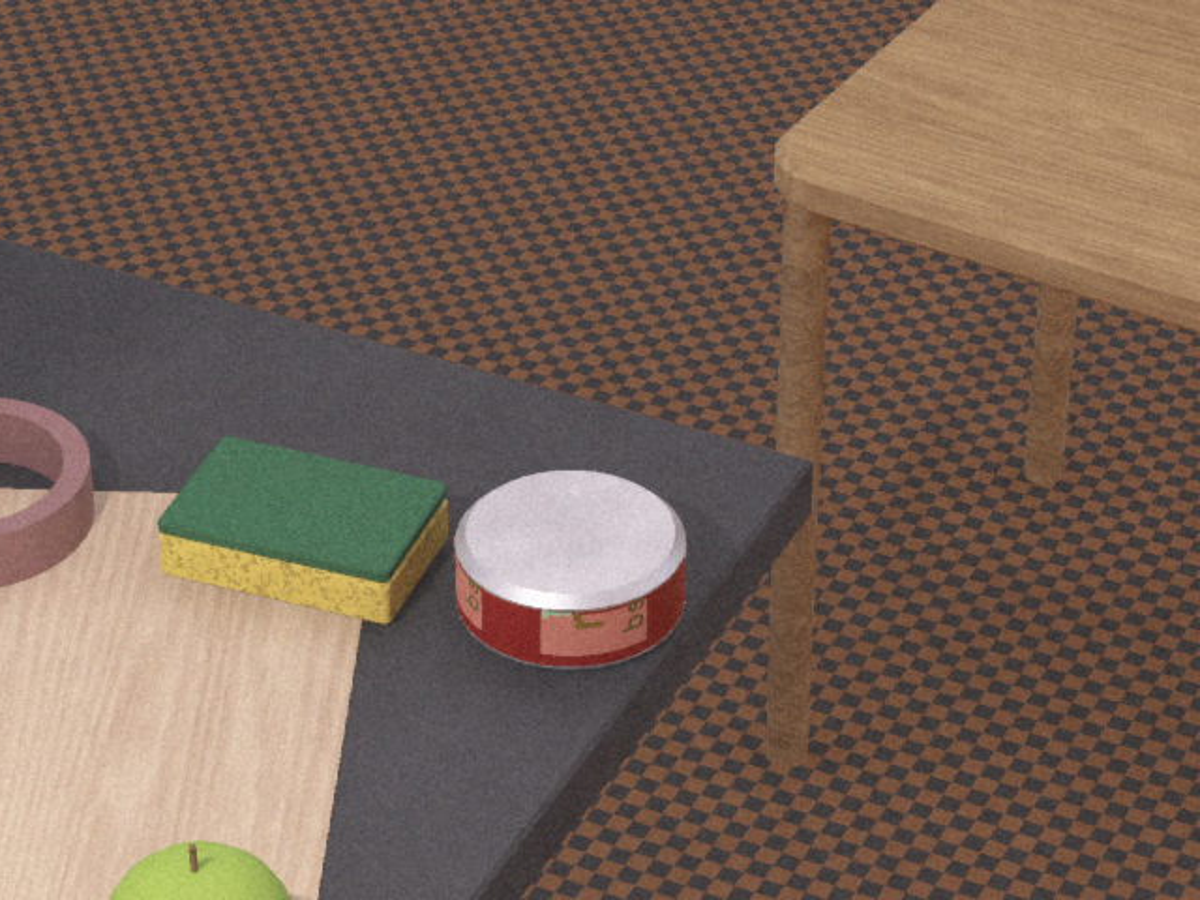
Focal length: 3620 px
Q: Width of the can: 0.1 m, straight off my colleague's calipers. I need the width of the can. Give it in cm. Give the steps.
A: Real span = 10.0 cm (as stated)
No estimate is needed, so the answer is 10.0 cm.
